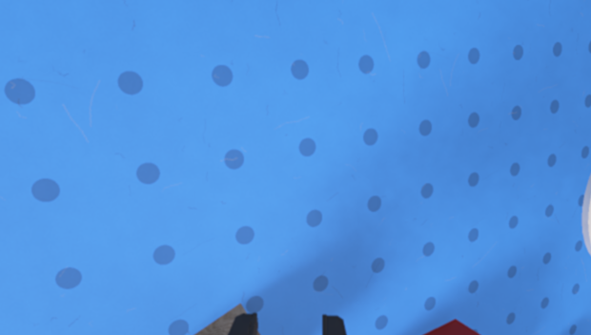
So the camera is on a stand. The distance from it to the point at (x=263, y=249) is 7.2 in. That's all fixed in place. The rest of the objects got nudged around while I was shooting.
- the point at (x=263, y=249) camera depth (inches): 7.2
